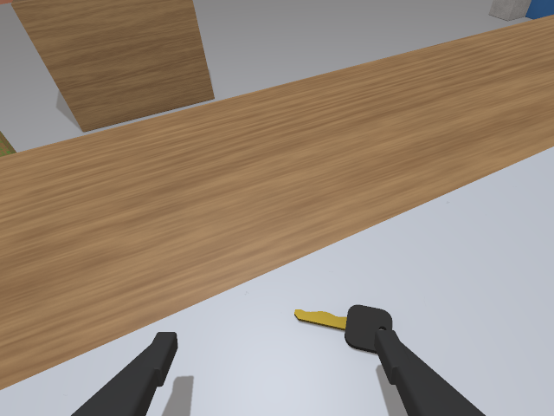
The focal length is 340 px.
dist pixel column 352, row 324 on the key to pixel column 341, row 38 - 87in
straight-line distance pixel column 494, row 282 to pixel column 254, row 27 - 98in
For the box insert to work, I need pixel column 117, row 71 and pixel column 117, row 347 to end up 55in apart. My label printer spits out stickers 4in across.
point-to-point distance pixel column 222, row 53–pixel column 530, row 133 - 80in
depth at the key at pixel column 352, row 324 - 7in
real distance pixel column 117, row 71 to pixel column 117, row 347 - 59in
